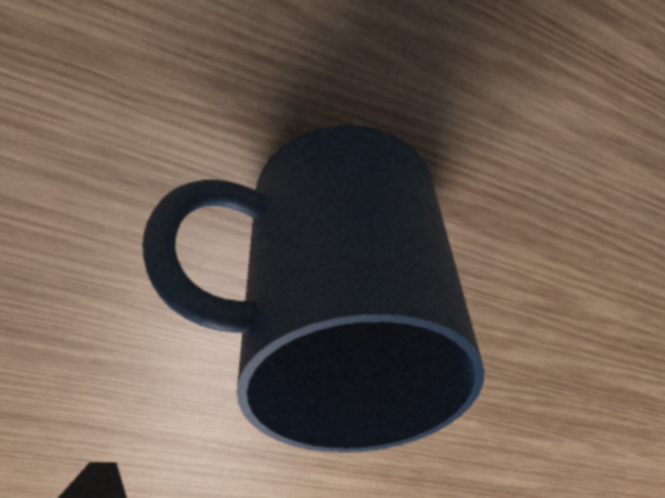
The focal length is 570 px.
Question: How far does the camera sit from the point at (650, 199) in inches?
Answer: 10.1 inches

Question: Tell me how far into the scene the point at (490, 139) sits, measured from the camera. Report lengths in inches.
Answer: 9.1 inches

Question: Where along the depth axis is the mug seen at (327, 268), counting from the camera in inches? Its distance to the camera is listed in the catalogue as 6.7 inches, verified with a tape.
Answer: 6.7 inches

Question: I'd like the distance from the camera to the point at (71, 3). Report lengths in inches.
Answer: 7.4 inches

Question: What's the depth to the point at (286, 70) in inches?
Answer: 8.2 inches

